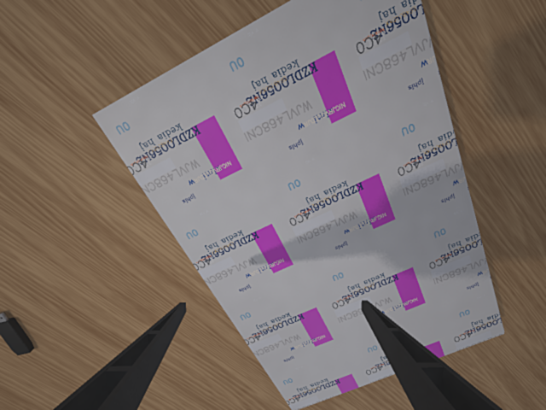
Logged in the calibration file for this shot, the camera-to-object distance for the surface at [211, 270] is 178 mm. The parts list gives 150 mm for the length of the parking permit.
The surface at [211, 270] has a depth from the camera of 178 mm.
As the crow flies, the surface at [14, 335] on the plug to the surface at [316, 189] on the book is 284 mm.
